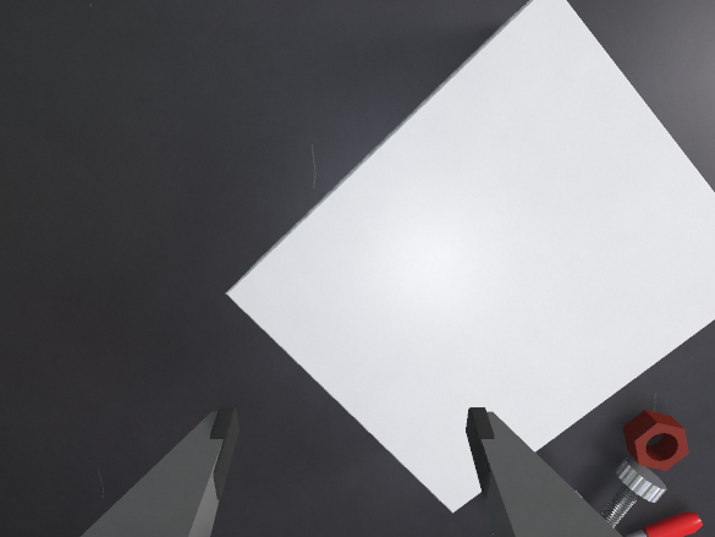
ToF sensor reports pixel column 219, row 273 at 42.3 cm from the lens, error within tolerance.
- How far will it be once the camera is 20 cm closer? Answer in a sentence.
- That would be 22.3 cm.
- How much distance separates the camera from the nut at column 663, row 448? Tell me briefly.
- Depth: 43.8 cm.
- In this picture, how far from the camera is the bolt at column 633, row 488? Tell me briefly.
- 42.3 cm from the camera.
